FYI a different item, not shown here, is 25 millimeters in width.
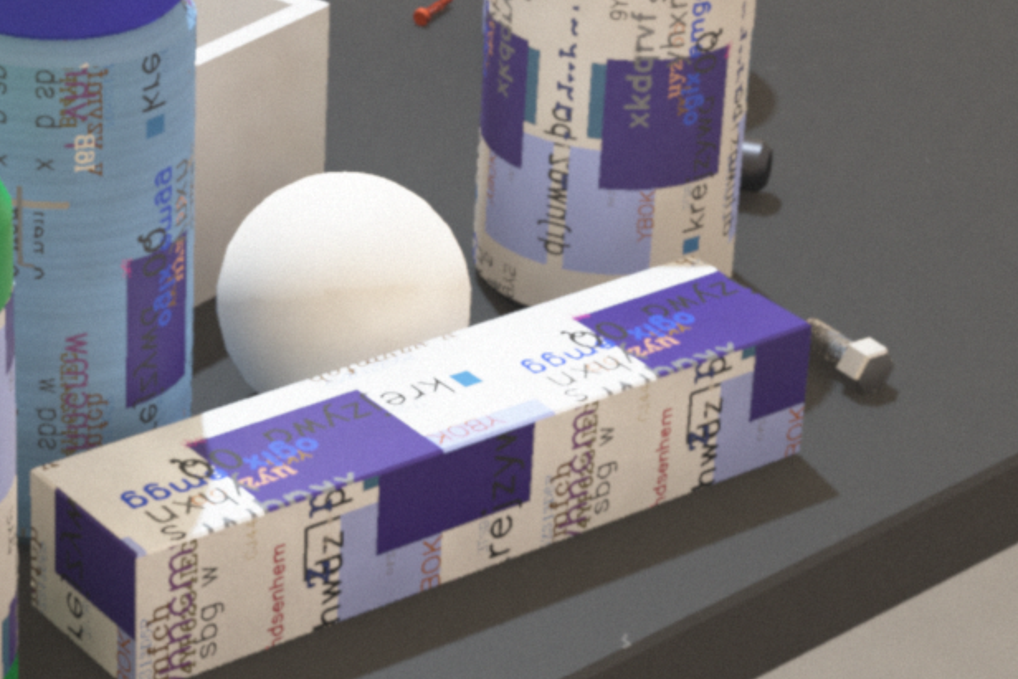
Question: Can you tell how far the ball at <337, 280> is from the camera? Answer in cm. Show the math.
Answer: Physical size: about 6.3 cm
Endpoints: (217, 308), (450, 233)
Size in the image = sqrt((450 - 217)^2 + (308 - 233)^2) = 245 px
Focal length: about 3470 px
Depth = focal length * physical size / size in the image = 3470 * 6.3 / 245 = 89.2 cm
